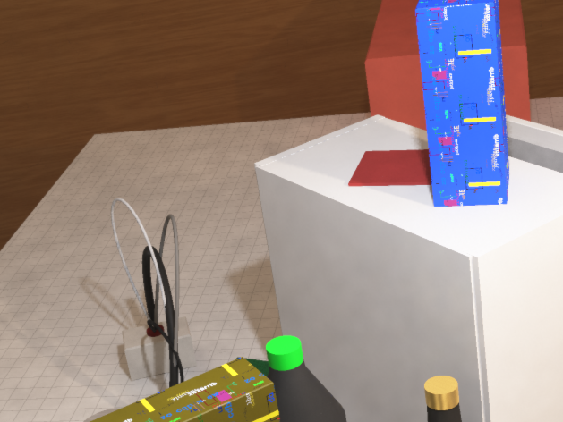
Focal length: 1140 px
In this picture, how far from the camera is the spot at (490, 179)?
approximately 108.3 cm
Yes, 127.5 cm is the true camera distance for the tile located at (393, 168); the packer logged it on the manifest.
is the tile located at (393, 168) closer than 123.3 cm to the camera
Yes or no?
no
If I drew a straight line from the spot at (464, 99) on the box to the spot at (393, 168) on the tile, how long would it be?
approximately 17.6 cm
